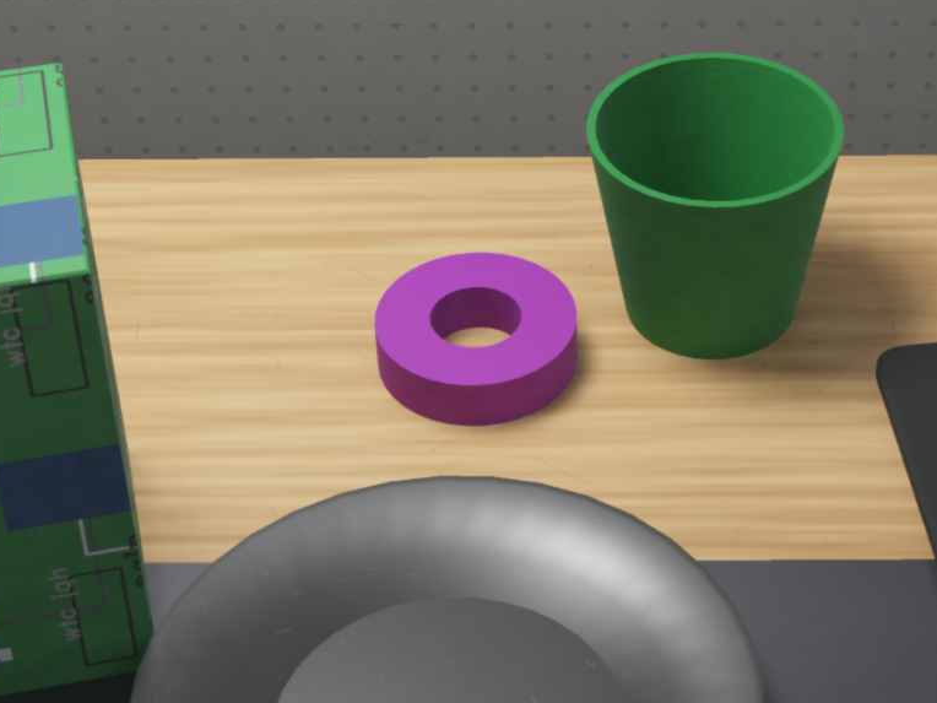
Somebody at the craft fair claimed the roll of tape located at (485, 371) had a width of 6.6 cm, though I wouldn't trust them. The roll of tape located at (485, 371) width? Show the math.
Depth ≈ 89.8 cm
Edges: (375, 339), (577, 339)
Apparent size = 577 - 375 = 202 px
Focal length ≈ 2610 px
True size = depth × apparent size / focal length = 89.8 × 202 / 2610 = 7.0 cm
